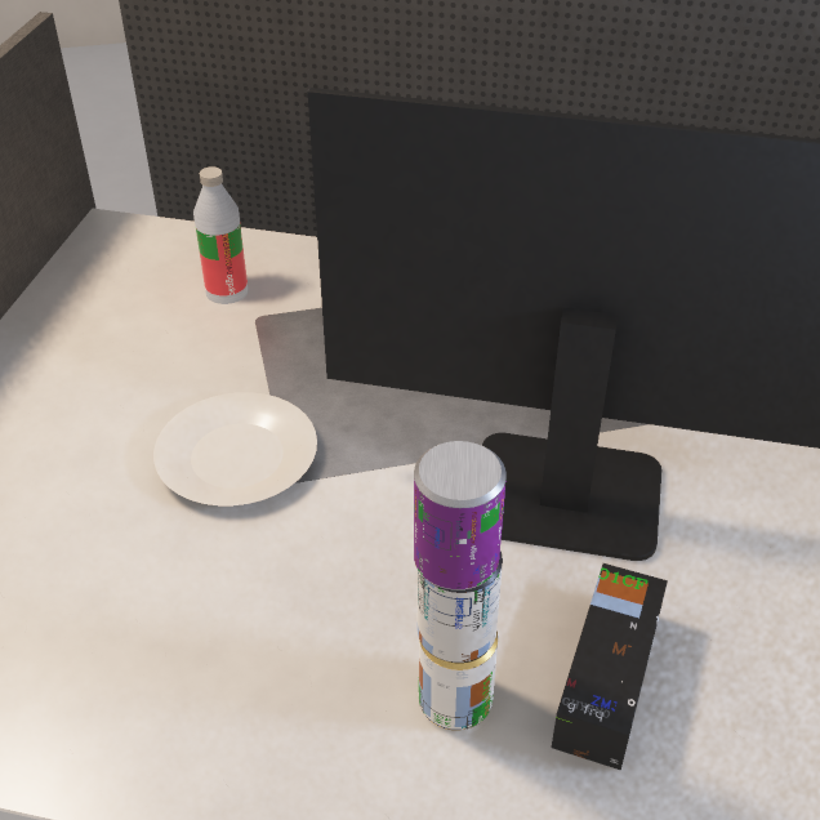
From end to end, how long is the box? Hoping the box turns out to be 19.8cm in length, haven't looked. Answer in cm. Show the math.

Depth ≈ 108.5 cm
Edge pixels: (584, 758), (631, 572)
Size in pixels = √((631 - 584)² + (758 - 572)²) = 192 px
Focal length ≈ 1100 px
Actual size = depth × size in pixels / focal length = 108.5 × 192 / 1100 = 18.9 cm
